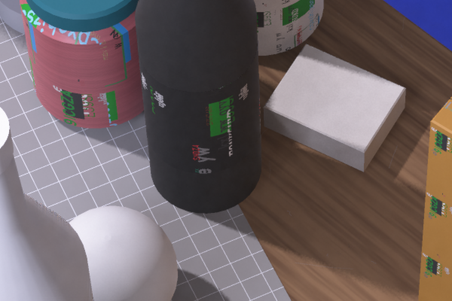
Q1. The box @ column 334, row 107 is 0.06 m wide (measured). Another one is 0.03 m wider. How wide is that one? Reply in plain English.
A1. It works out to 0.09 m.

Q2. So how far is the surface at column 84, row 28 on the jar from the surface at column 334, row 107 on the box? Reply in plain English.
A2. 0.14 m

